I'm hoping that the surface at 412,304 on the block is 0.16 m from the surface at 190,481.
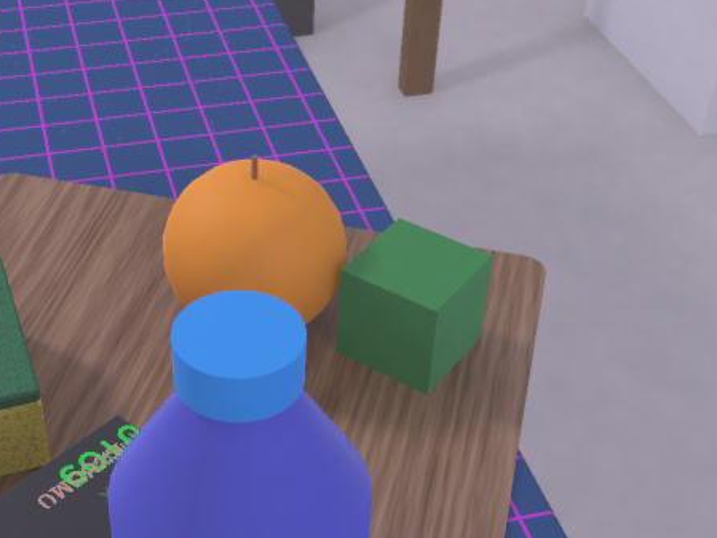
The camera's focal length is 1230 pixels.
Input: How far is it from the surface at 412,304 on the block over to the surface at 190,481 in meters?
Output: 0.216 m
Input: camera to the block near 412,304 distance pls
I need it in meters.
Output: 0.48 m
